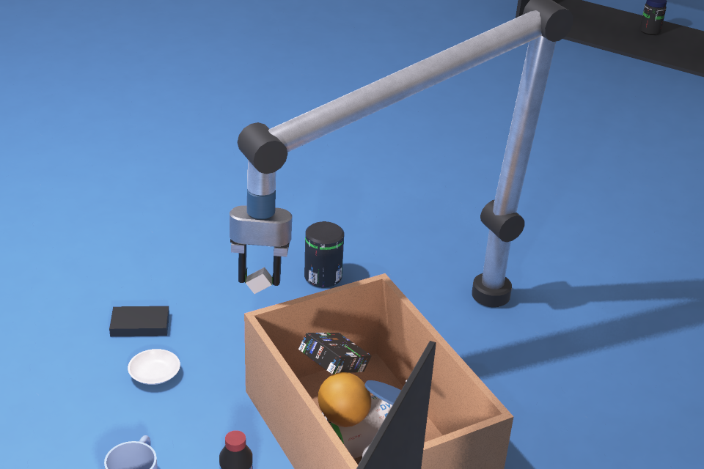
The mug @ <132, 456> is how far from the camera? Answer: 1.58 m
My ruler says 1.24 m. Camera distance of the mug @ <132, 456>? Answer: 1.24 m
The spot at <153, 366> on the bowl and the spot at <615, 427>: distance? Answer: 0.62 m
